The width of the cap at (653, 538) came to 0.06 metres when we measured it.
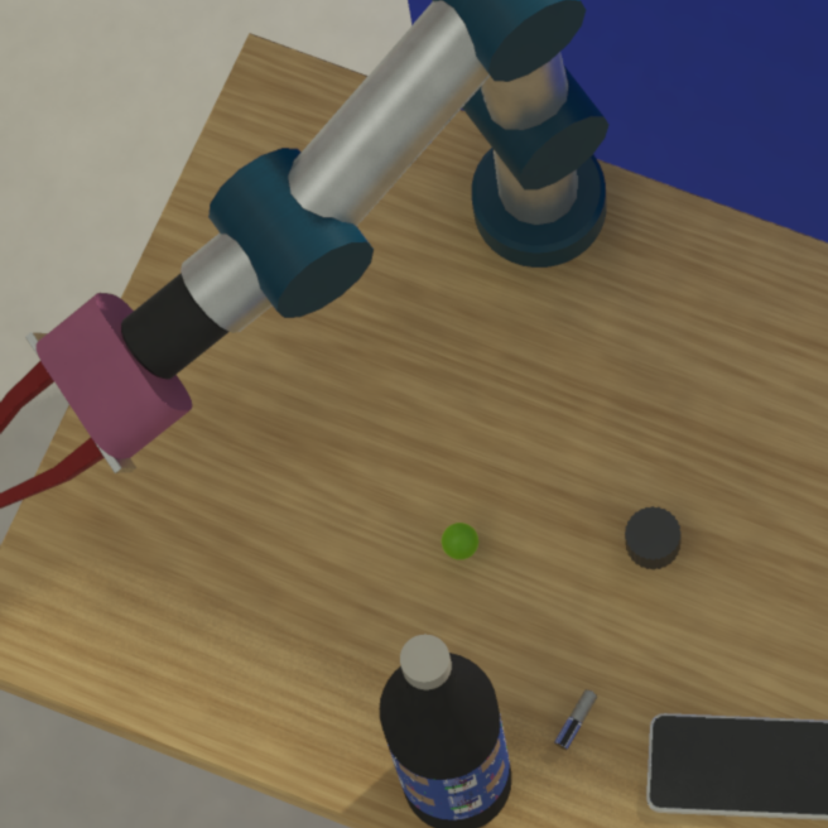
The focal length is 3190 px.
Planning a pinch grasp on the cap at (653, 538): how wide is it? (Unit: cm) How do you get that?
True span ≈ 6.0 cm (given)
There's nothing to calculate: the width is 6.0 cm.
